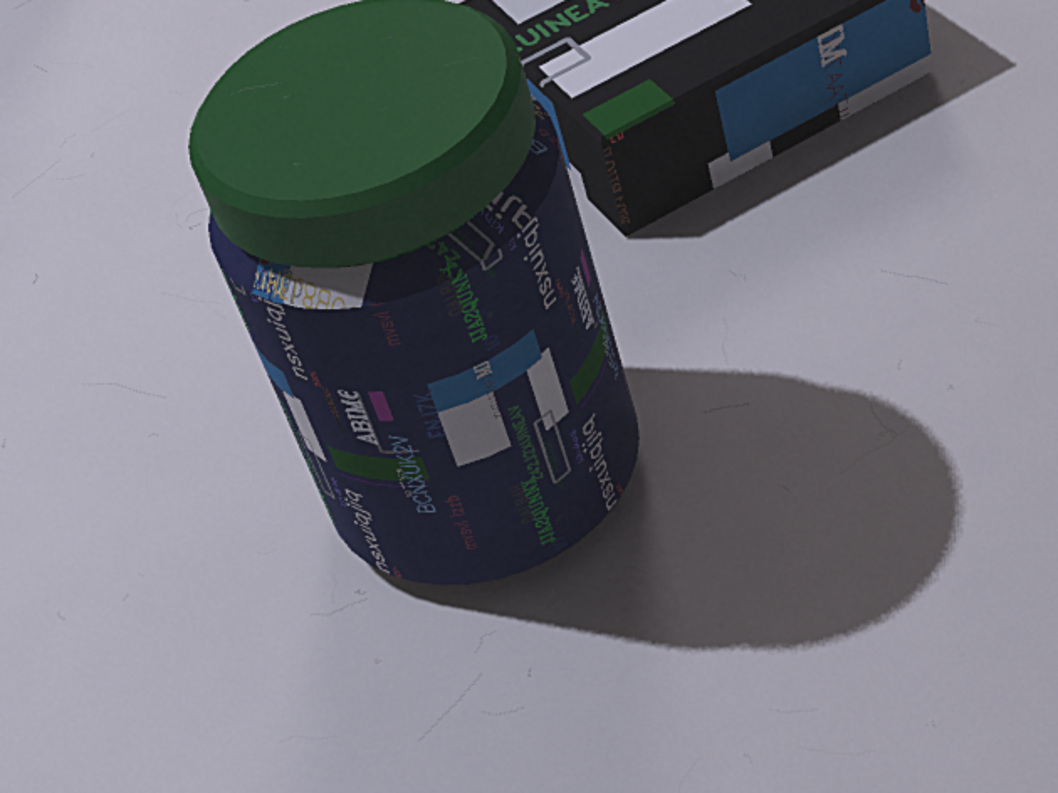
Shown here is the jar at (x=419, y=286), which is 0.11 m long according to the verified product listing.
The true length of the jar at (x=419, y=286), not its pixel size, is 0.11 m.
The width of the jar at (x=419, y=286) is 0.061 m.
